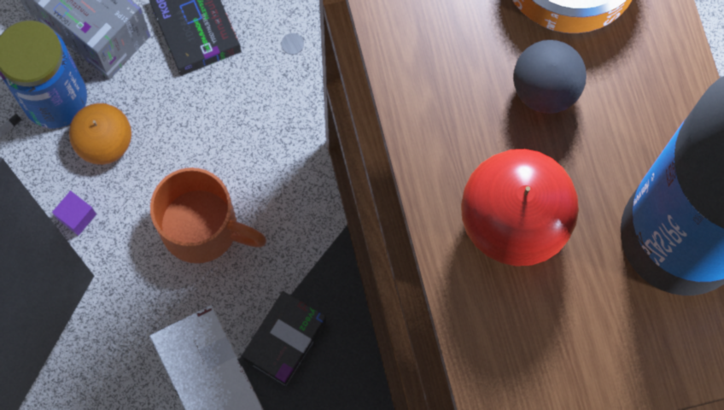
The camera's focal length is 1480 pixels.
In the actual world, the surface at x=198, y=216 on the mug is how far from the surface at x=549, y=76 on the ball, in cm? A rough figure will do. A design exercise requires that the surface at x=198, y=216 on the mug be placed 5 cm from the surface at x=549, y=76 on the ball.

They're about 68 cm apart.

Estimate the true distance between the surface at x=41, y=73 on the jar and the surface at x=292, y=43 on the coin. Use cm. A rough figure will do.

I'd say 28 cm.

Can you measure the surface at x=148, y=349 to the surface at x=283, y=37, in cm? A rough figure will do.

About 35 cm.

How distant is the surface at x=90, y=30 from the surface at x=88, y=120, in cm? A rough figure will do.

roughly 9 cm

